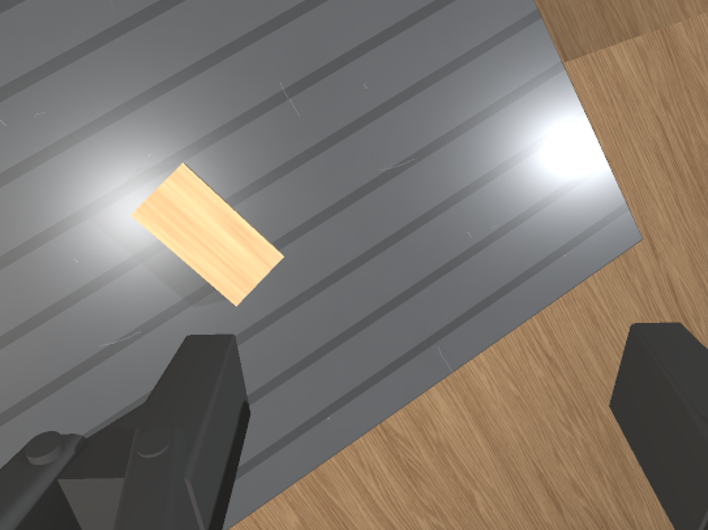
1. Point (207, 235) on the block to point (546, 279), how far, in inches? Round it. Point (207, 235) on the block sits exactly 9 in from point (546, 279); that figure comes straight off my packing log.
9
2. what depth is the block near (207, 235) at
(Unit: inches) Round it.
12
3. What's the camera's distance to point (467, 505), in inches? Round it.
55
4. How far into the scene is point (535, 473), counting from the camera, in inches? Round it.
56
